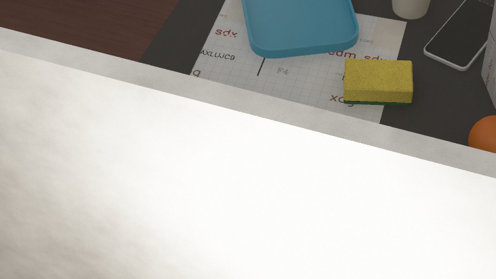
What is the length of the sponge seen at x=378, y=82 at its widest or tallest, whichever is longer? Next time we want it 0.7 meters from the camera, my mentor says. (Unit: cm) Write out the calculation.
Distance from the camera ≈ 138.5 cm
Edges: (344, 81), (412, 83)
Span in the image = √((412 − 344)² + (83 − 81)²) = 68 px
Focal length ≈ 960 px
Real span = distance from the camera × span in the image / focal length = 138.5 × 68 / 960 = 9.8 cm
